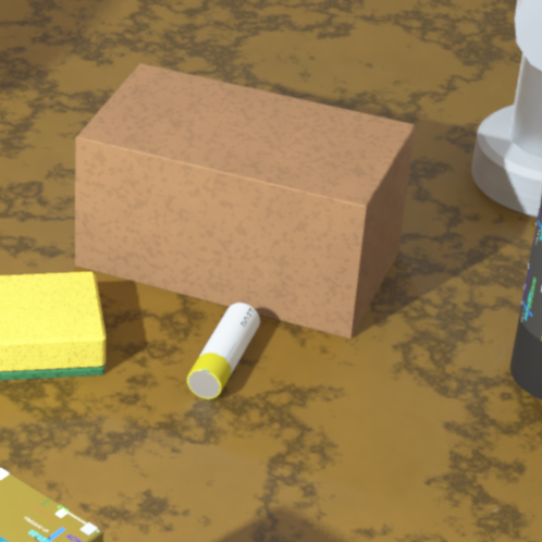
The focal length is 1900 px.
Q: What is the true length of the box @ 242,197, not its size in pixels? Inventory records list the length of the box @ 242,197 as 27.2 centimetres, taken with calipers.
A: 27.2 centimetres
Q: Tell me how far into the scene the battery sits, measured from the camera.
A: roughly 143.8 centimetres
